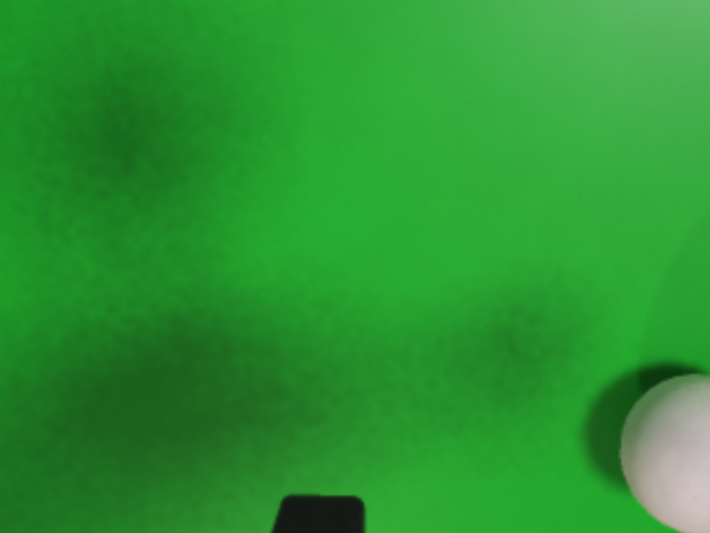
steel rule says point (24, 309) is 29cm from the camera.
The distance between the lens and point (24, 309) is 29cm.
